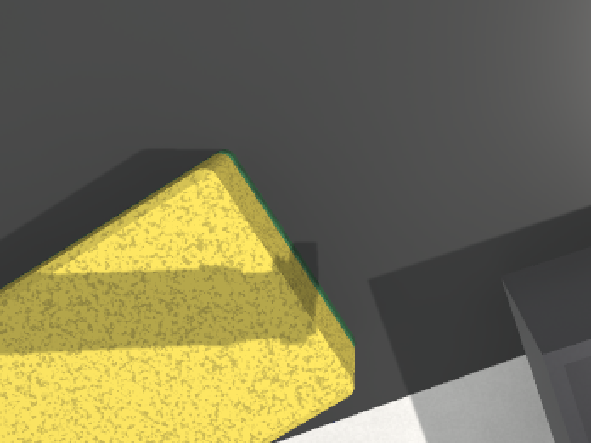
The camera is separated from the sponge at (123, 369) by 20cm.
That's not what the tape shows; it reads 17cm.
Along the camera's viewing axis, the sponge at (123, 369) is 17cm out.
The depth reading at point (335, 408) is 20cm.
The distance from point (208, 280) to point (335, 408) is 5cm.
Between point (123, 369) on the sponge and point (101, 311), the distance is 1cm.
